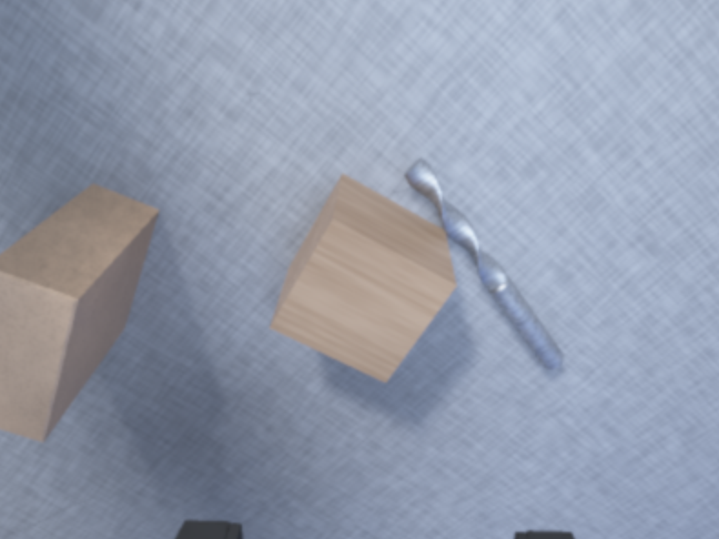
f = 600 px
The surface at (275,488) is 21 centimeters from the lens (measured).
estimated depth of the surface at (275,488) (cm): 21
